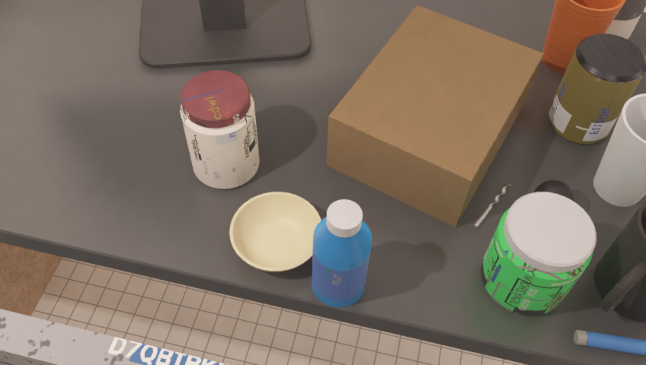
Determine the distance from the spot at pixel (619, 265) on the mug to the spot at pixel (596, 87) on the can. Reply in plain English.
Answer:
approx 196 mm
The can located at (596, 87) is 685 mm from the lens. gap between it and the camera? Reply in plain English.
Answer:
It's 685 mm, as stated.
